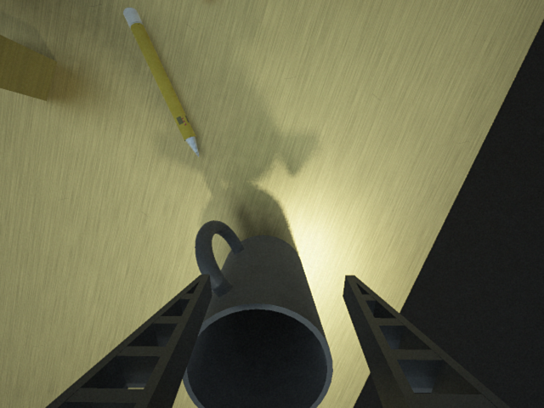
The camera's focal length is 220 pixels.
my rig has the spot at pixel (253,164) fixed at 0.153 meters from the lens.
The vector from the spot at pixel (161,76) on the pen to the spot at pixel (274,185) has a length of 0.098 meters.
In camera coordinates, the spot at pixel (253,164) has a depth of 0.153 meters.
